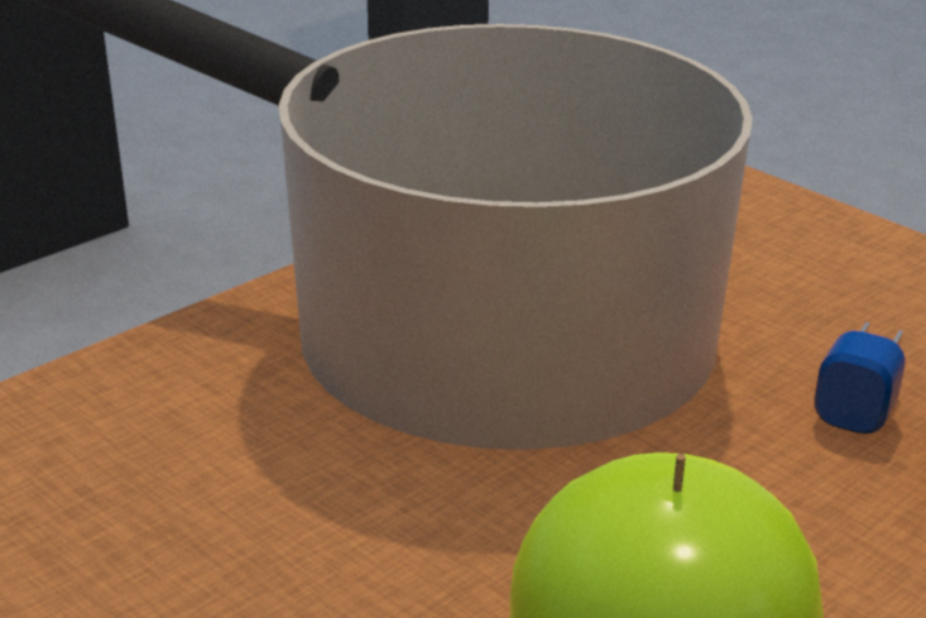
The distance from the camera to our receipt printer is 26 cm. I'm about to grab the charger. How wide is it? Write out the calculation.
Distance ≈ 53.5 cm
Endpoints: (820, 367), (899, 386)
Size in pixels = √((899 - 820)² + (386 - 367)²) = 81 px
Focal length ≈ 1510 px
True size = distance · size in pixels / focal length = 53.5 · 81 / 1510 = 2.9 cm
